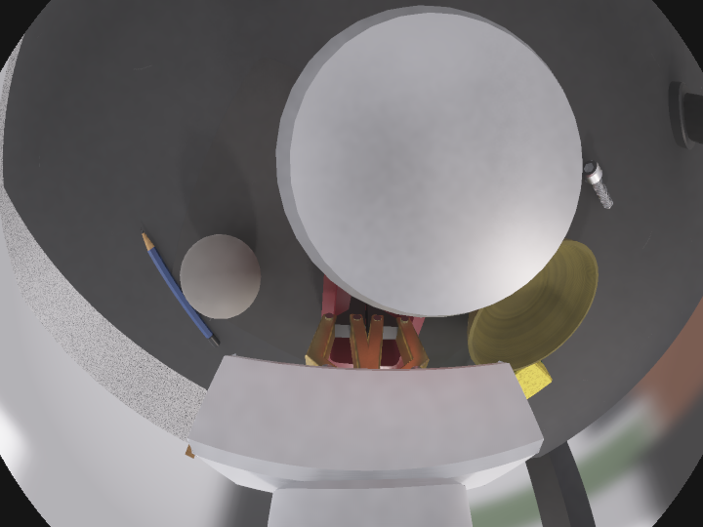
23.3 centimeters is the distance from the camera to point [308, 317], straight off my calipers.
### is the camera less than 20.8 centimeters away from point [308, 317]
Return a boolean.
False

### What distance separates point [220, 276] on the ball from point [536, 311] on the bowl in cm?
29.4 centimeters.

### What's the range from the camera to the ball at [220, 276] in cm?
14.7 centimeters.

